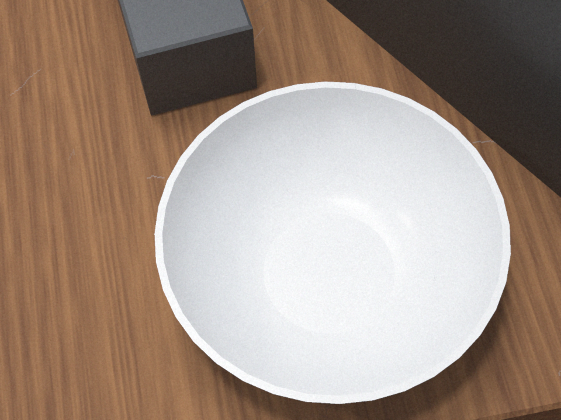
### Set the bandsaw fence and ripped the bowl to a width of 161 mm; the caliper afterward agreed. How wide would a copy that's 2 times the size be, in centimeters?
32.2

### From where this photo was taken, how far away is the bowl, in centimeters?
50.1

